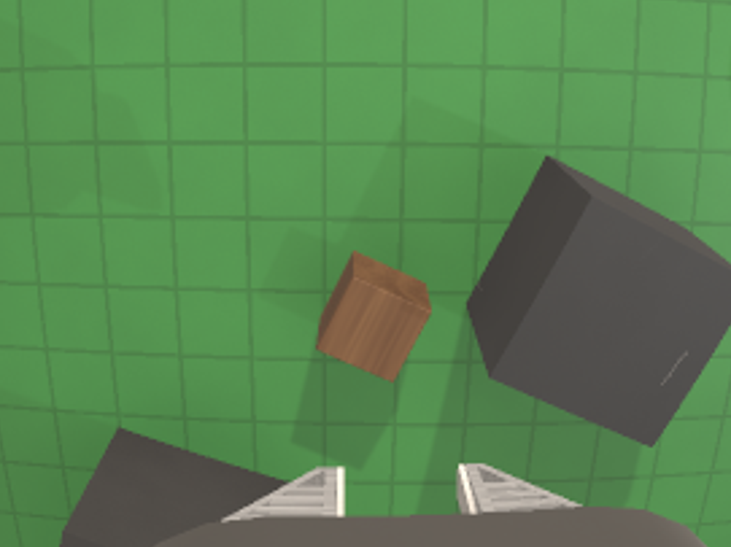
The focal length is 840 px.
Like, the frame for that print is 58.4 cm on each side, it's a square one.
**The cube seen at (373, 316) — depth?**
22.3 cm.

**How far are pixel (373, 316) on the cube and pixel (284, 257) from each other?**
3.5 cm.

